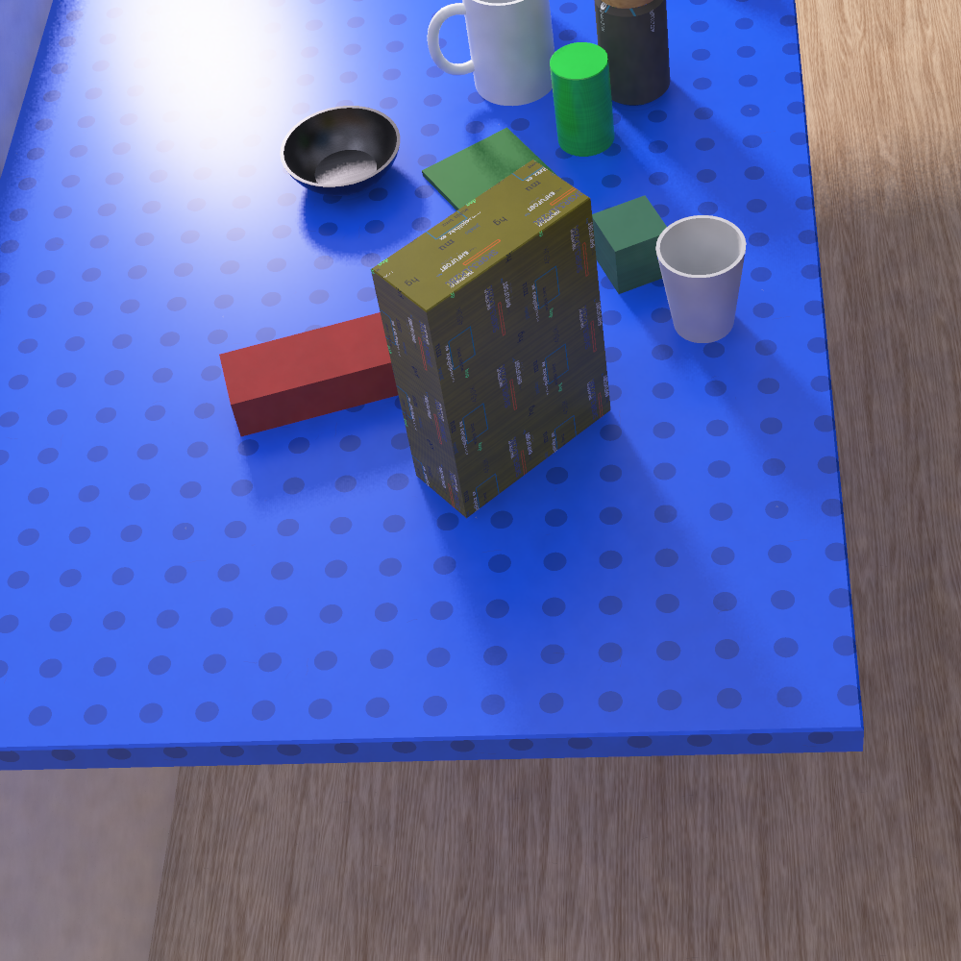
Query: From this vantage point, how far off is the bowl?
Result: About 1.71 meters
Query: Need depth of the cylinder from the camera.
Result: About 1.63 meters
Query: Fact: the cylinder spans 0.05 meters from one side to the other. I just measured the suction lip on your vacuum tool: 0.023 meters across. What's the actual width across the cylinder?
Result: 0.05 meters
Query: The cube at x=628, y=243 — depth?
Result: About 1.61 meters
